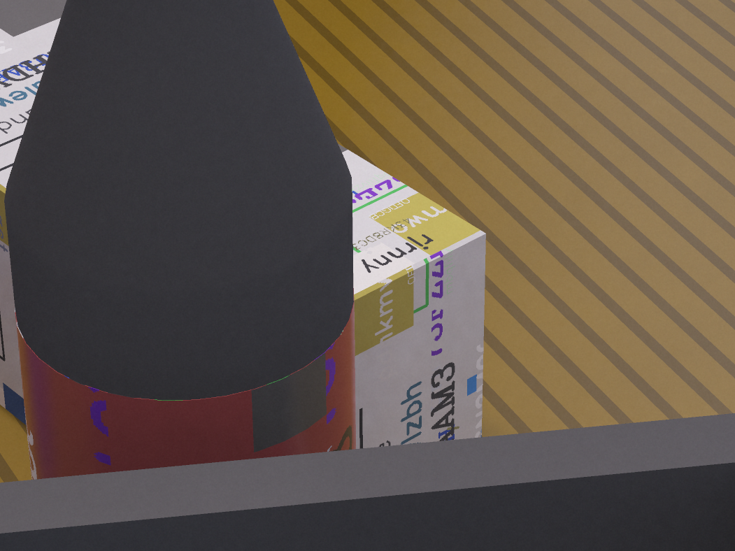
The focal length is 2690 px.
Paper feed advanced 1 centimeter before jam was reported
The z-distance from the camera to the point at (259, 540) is 42 centimeters.
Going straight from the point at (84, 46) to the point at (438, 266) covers 16 centimeters.
